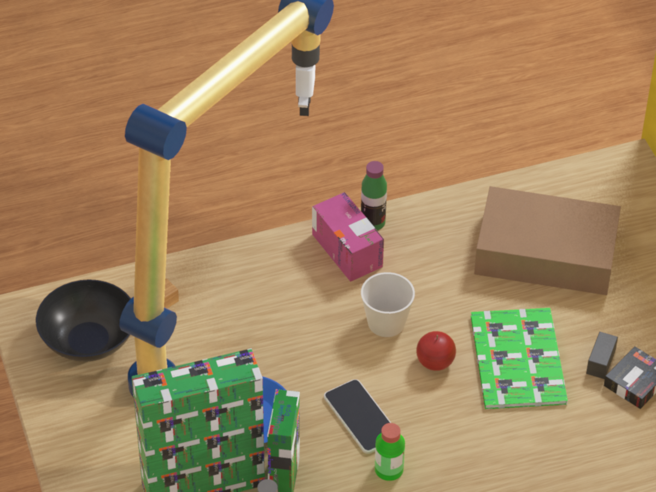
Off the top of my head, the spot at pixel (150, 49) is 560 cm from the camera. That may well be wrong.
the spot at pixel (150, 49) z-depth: 504 cm
